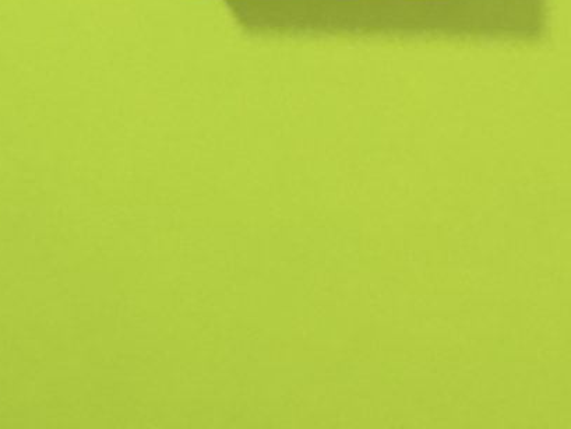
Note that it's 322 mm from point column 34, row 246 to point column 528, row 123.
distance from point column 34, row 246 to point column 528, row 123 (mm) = 322
